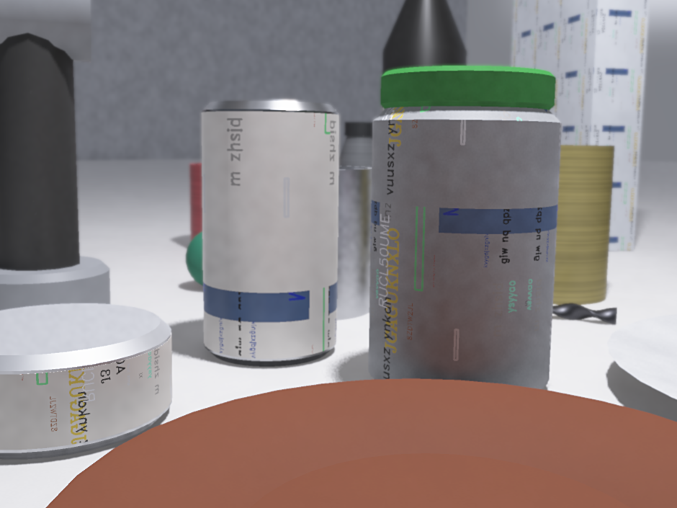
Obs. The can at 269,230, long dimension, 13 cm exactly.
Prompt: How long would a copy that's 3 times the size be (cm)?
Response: 39 cm

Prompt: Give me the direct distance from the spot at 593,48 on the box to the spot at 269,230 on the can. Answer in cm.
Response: 53 cm

